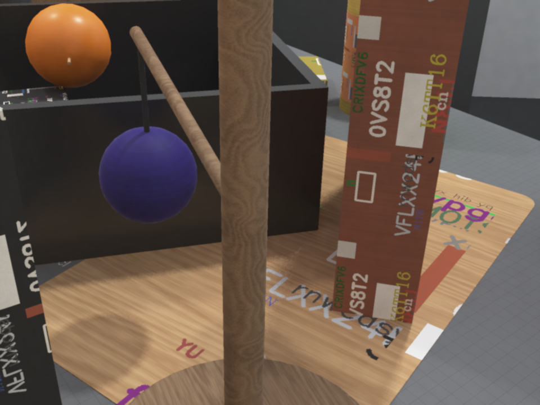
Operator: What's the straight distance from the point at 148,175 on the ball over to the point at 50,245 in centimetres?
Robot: 15
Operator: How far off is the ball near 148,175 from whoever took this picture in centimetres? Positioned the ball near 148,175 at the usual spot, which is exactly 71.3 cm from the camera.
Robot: 71.3
